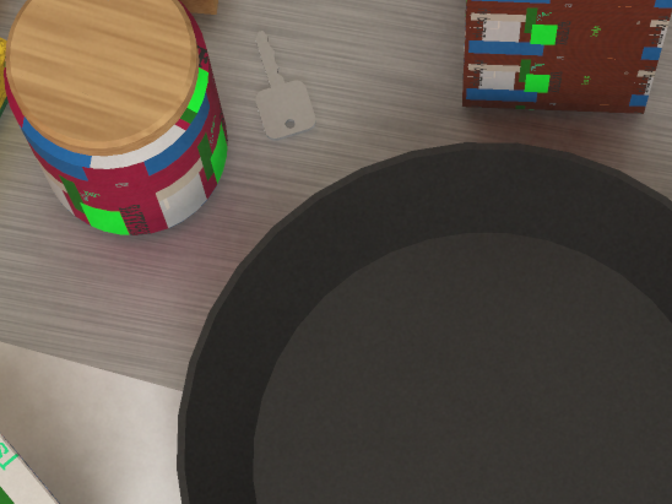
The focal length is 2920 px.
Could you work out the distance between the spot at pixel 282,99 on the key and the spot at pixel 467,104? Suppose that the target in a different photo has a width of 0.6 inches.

3 inches

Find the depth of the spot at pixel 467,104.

46.9 inches

